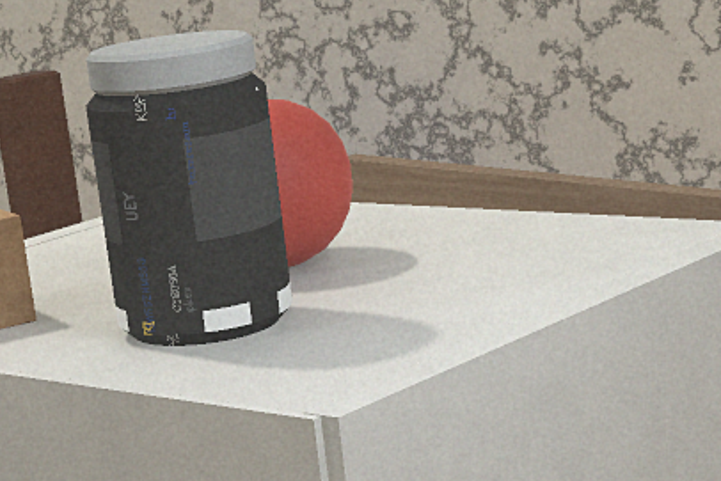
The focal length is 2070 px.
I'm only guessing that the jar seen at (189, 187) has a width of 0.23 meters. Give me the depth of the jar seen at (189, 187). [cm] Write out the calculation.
Actual size: about 6.8 cm
Edges: (99, 202), (275, 176)
Apparent size = sqrt((275 - 99)^2 + (202 - 176)^2) = 178 px
Distance = focal length * actual size / apparent size = 2070 * 6.8 / 178 = 79.1 cm
